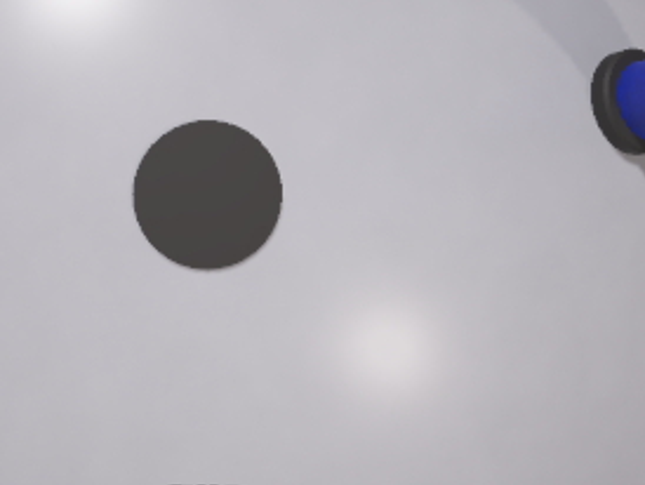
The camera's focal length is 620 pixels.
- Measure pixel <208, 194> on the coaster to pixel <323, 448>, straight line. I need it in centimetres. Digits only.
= 20
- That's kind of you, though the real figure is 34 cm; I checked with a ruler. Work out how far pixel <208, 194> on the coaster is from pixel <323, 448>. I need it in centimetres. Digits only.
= 34
